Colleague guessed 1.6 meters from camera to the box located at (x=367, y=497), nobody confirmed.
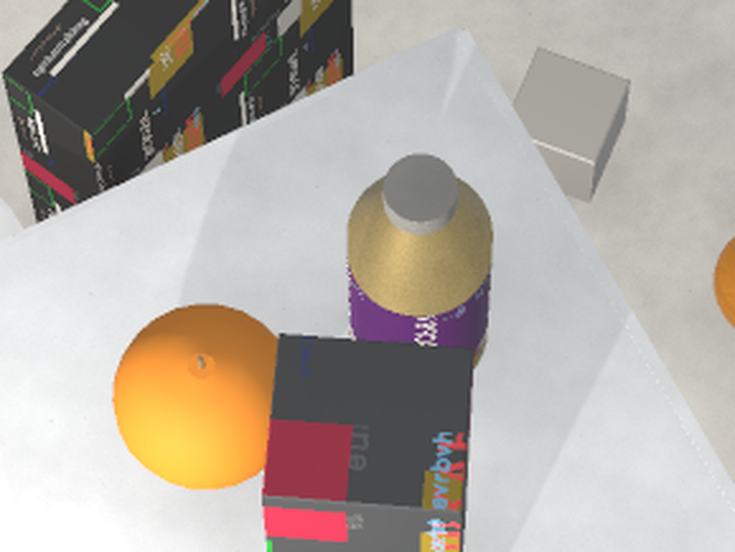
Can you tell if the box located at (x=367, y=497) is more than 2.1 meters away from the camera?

Nope.

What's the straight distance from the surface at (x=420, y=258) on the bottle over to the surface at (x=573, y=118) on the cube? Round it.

~0.4 meters.

